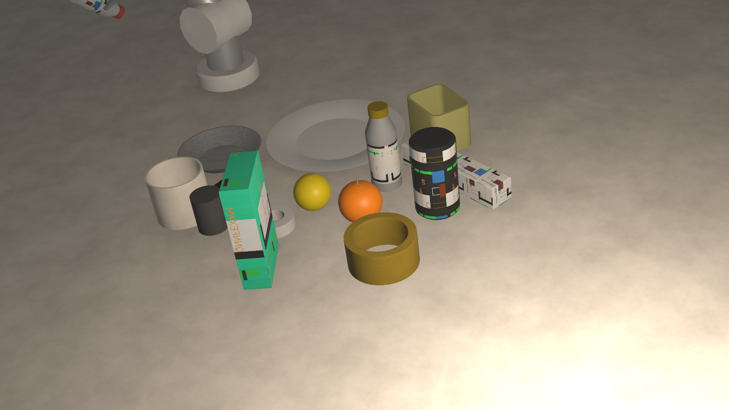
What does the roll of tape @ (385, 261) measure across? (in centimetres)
9.7 centimeters
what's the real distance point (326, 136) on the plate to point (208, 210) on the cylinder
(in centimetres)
29.9 centimeters
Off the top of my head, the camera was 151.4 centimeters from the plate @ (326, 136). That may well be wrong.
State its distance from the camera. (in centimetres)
149.9 centimeters
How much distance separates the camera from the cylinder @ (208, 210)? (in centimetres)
128.2 centimeters
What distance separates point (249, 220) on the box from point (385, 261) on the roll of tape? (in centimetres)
18.4 centimeters
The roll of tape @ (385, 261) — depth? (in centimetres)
114.6 centimeters
